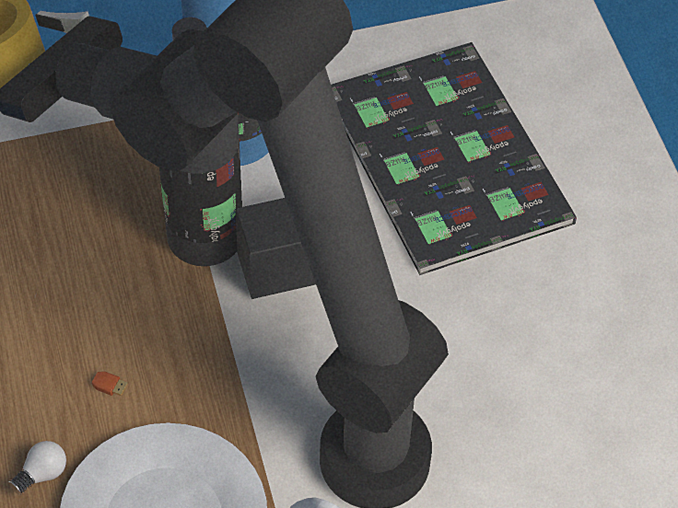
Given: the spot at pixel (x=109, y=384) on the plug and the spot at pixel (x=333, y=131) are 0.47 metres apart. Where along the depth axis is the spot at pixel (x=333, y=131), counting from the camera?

1.22 metres

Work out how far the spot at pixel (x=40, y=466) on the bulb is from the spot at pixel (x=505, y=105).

0.61 metres

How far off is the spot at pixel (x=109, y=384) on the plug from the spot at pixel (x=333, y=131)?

0.47 metres

